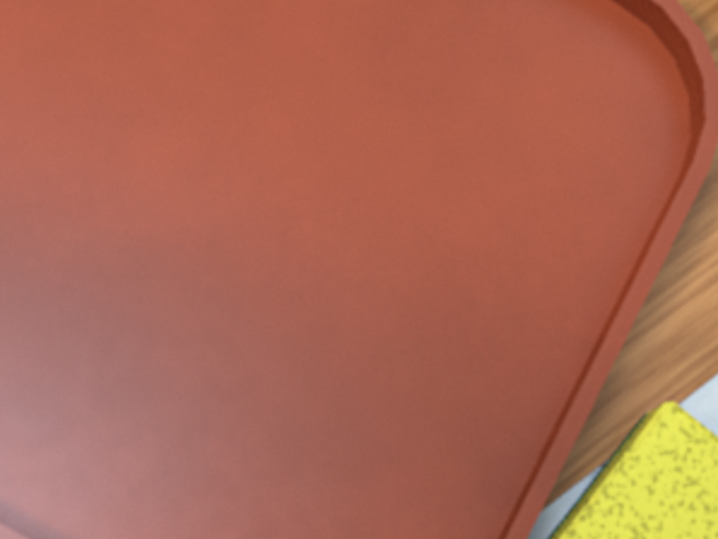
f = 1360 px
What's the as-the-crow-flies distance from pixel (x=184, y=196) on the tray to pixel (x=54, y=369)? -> about 7.2 cm
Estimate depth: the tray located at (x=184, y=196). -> about 45 cm
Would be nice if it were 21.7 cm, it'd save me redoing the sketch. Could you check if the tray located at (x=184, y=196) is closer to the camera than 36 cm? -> no
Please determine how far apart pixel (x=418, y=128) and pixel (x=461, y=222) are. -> about 3.6 cm
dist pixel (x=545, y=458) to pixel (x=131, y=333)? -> about 13.8 cm
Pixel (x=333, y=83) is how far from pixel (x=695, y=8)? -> about 13.4 cm
